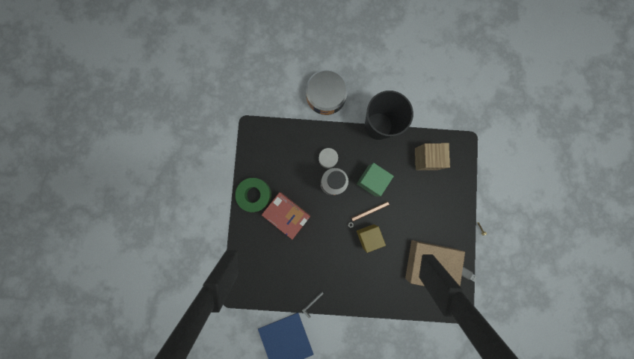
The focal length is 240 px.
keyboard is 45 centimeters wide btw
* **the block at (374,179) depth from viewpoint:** 46.2 centimeters
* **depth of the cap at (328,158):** 49.1 centimeters
